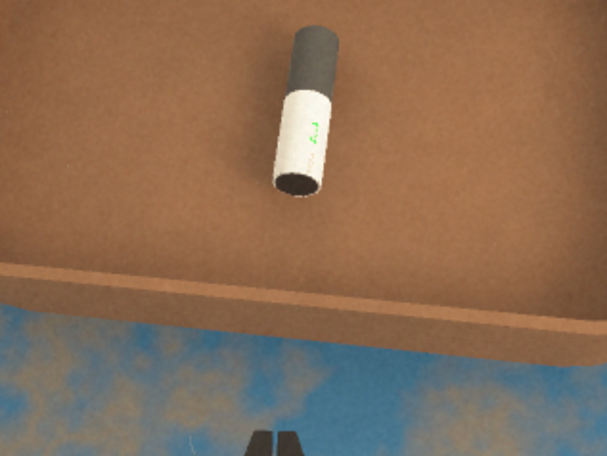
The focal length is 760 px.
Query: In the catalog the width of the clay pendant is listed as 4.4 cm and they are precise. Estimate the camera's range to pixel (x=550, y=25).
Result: About 32.8 cm.
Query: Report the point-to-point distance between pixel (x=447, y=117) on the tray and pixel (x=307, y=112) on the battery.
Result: About 5.8 cm.
